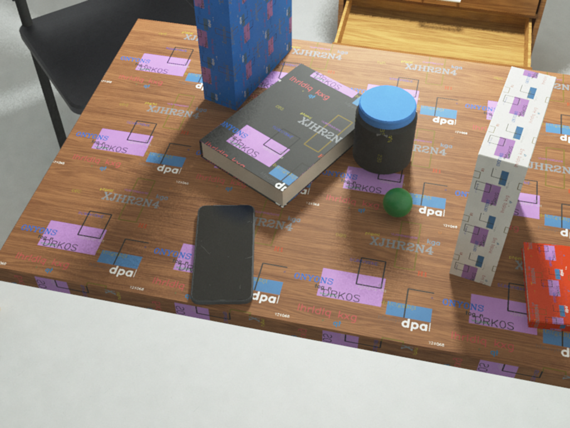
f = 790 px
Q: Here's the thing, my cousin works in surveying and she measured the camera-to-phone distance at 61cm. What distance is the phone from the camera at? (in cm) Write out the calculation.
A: Distance = 61.0 cm (your figure)
So the depth is 61.0 cm.
